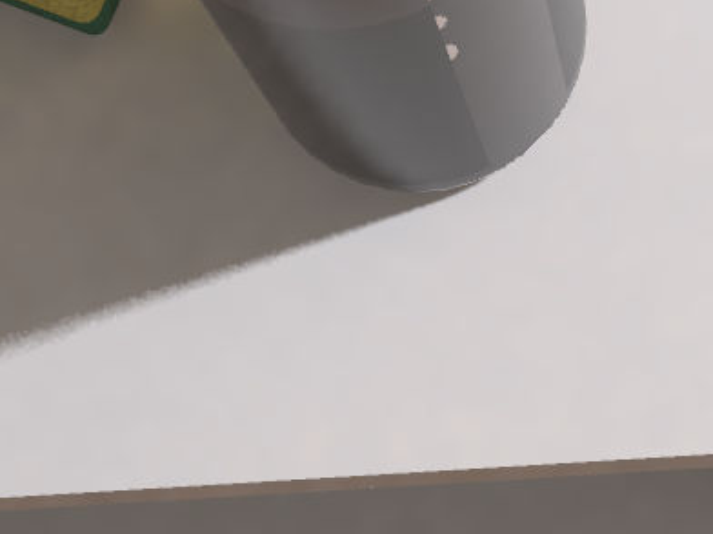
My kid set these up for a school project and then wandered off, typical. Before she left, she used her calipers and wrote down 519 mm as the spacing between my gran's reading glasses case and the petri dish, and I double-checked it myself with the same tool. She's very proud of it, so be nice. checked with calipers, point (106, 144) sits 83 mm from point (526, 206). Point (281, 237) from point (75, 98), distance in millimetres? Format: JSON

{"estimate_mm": 50}

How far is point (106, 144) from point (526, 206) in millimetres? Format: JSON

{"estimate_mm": 83}

